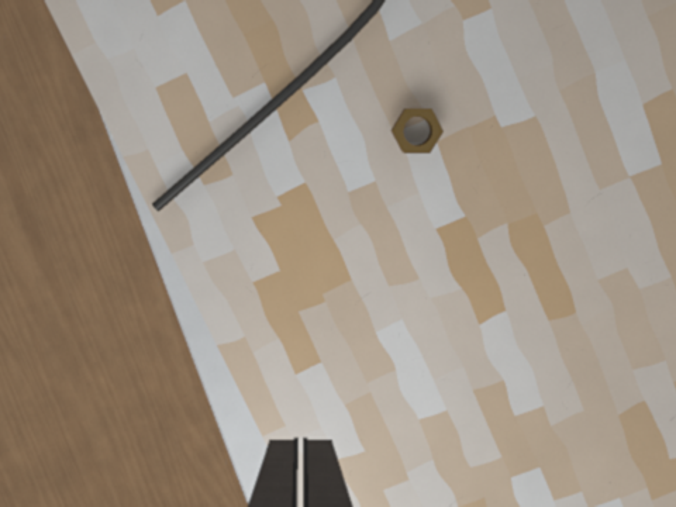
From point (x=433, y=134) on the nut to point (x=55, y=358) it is 112.7 cm.
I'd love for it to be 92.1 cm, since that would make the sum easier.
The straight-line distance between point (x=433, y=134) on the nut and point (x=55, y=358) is 112.7 cm.
